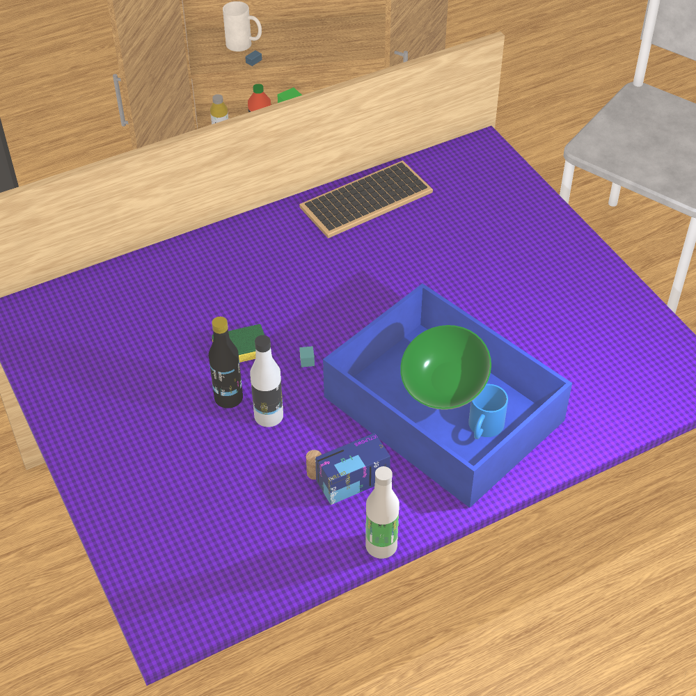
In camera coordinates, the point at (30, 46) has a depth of 4.46 metres.
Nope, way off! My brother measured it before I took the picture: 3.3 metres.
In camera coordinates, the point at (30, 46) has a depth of 3.3 metres.
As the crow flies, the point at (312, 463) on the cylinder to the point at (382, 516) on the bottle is 0.18 metres.
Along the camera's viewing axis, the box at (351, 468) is 1.73 metres out.
